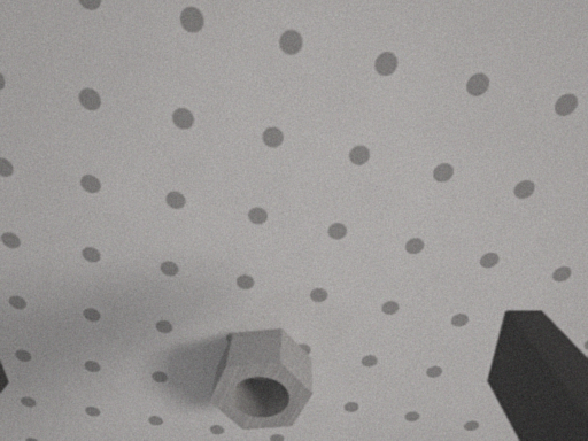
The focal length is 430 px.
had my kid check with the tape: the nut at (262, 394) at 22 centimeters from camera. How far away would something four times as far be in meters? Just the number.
0.88
